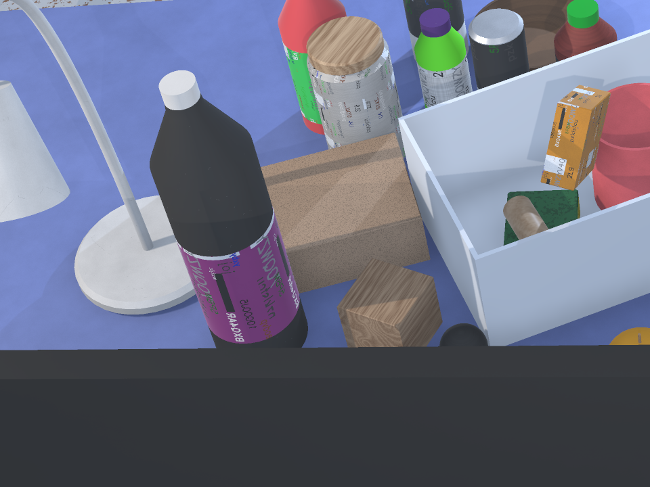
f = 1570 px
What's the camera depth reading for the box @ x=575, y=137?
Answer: 1.339 m.
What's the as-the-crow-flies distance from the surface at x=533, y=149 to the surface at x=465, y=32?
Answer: 0.204 m.
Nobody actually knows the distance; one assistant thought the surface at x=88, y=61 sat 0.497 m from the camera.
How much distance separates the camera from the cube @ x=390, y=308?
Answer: 1.369 m.
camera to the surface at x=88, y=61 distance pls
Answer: 1.801 m.
